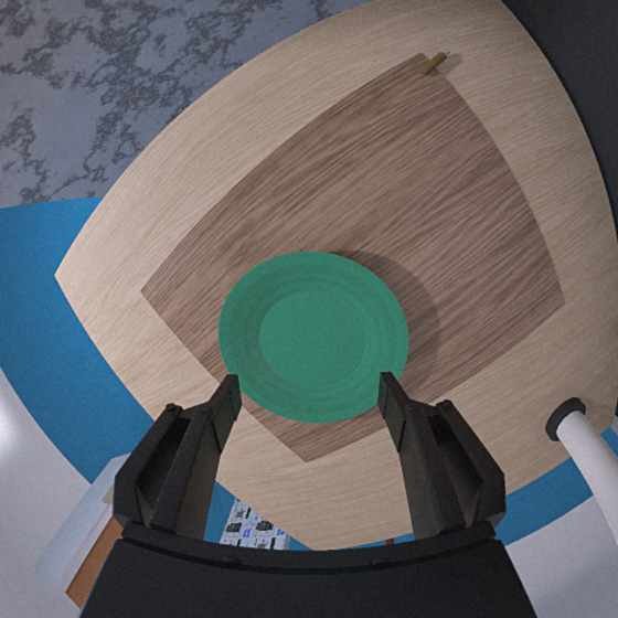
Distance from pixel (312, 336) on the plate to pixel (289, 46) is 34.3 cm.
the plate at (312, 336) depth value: 32.5 cm
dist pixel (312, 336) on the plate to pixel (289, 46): 34.3 cm
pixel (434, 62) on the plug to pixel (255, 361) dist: 41.1 cm
